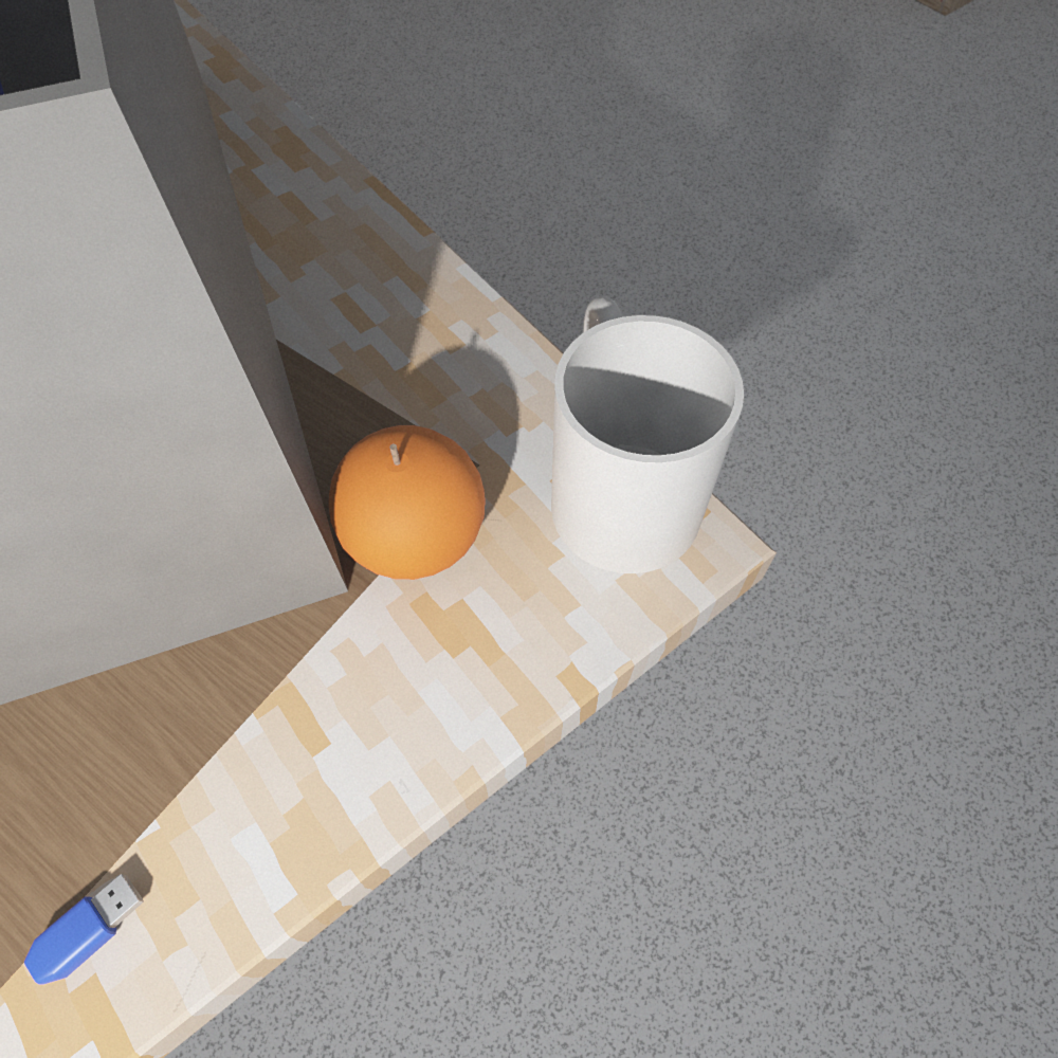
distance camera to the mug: 0.35 metres
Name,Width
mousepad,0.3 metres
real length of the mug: 0.1 metres
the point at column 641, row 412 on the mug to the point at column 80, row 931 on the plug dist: 0.28 metres
